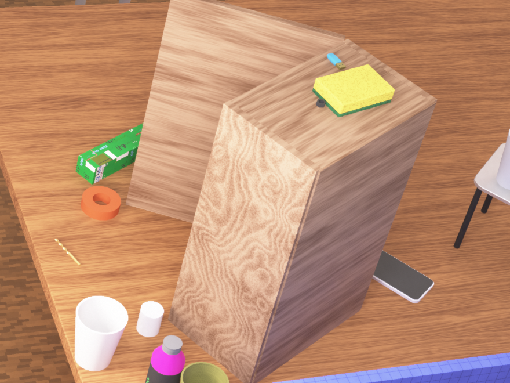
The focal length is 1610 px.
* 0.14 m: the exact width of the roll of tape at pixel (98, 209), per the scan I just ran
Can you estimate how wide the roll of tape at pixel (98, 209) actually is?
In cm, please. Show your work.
True size ≈ 14.0 cm (from the question)
No estimate is needed, so the answer is 14.0 cm.
